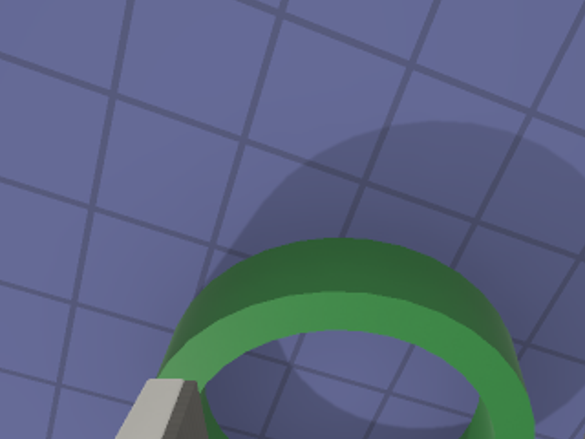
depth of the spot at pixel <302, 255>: 0.162 meters
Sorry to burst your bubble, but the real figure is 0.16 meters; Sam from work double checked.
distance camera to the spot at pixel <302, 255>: 0.16 meters
